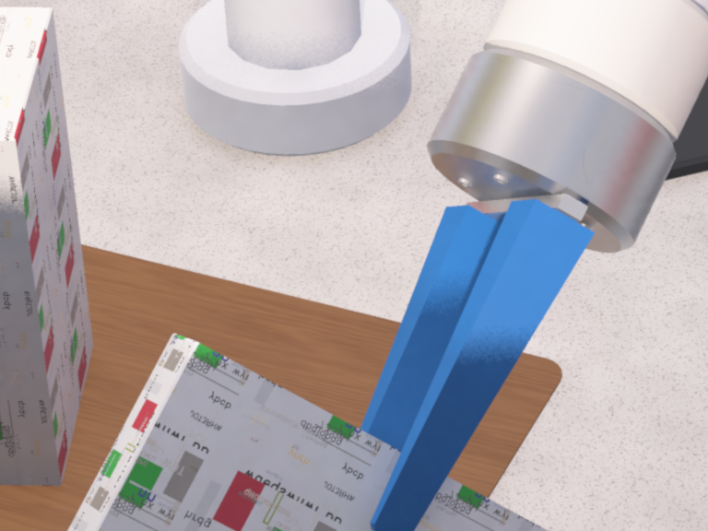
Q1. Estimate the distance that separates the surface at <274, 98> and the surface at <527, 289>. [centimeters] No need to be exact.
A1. ~42 cm

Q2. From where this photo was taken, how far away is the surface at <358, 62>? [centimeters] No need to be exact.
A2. ~145 cm

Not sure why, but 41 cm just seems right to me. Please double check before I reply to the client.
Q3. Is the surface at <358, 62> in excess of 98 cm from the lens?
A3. yes

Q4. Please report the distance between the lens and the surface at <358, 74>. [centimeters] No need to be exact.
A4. ~144 cm

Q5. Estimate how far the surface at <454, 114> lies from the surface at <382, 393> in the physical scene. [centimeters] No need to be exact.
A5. ~10 cm

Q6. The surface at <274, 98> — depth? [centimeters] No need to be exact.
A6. ~143 cm

